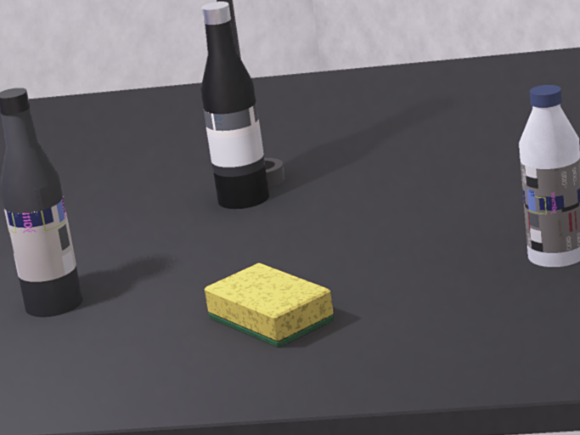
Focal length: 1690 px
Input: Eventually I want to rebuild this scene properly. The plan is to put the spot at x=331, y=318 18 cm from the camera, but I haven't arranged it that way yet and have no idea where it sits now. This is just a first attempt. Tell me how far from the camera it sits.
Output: About 162 cm
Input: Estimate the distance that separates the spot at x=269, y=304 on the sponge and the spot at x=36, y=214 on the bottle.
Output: About 26 cm
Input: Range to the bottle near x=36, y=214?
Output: About 168 cm
